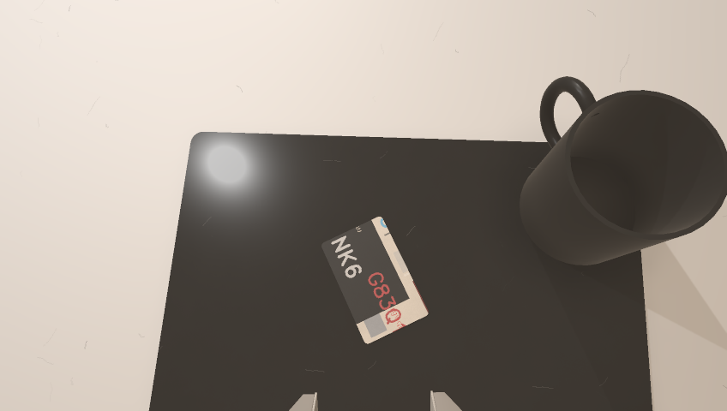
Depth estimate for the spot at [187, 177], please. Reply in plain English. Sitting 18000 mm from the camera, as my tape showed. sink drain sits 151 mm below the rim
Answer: About 417 mm, going by the photo. Is 18000 mm a typo?
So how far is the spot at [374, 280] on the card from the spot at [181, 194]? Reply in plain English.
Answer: Roughly 179 mm.
